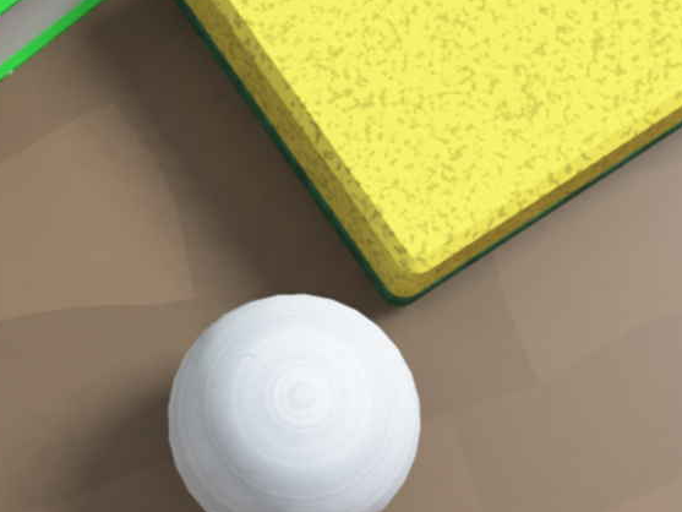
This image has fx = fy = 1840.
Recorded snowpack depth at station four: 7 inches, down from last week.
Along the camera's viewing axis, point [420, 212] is 12 inches out.
